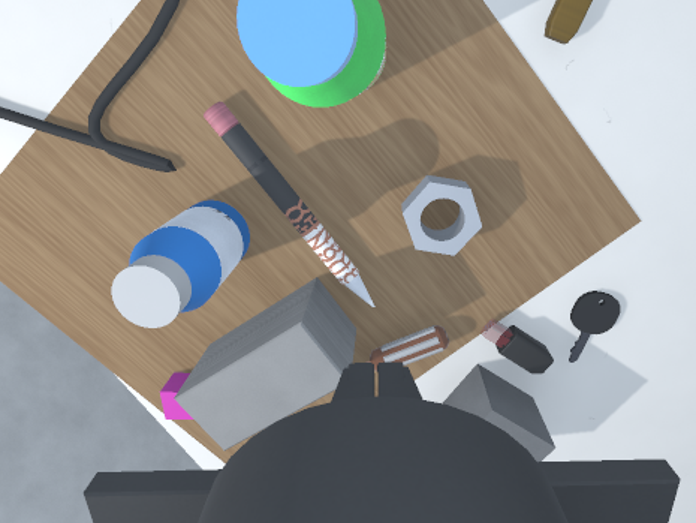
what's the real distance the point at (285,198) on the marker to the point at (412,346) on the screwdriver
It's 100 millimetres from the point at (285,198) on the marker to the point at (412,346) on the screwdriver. 100 millimetres
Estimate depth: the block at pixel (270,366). 212 millimetres
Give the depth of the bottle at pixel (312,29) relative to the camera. 102 millimetres
